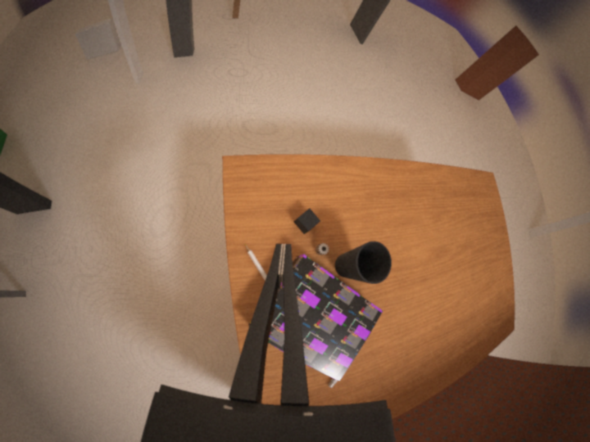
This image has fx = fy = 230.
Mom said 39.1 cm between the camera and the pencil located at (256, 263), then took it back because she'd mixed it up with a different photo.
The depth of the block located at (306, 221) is 44.7 cm.
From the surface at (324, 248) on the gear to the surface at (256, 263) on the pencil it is 13.9 cm.
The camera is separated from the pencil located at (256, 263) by 43.2 cm.
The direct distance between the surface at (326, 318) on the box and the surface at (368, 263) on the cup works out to 13.9 cm.
